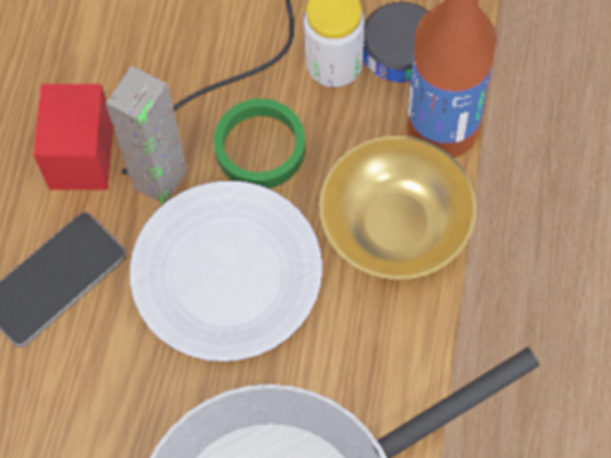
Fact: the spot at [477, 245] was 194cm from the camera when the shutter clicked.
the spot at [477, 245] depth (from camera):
194cm
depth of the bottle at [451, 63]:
104cm
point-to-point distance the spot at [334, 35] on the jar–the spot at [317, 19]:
2cm
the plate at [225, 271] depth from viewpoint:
115cm
